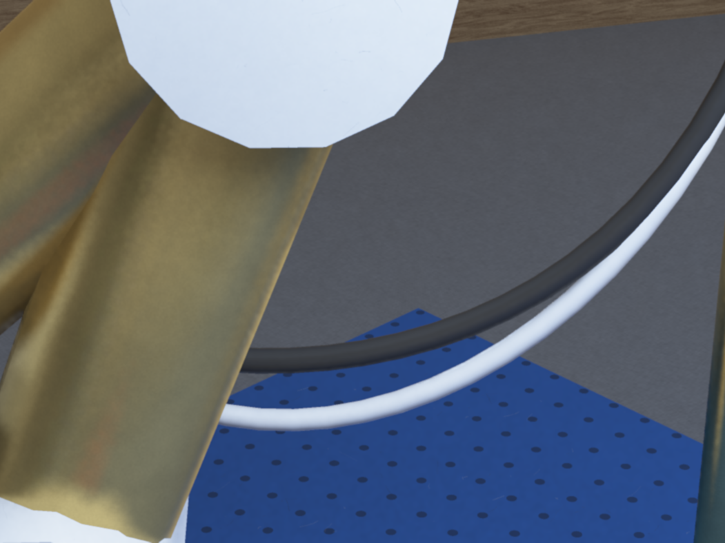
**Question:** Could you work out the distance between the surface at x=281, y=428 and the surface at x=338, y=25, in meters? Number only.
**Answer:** 0.363

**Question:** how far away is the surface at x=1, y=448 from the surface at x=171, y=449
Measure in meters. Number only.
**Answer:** 0.064

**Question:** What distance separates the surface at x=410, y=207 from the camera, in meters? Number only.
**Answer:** 3.142

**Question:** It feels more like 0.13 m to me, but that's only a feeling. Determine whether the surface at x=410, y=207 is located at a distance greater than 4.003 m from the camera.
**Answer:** no

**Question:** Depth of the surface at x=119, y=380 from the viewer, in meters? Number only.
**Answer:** 0.61

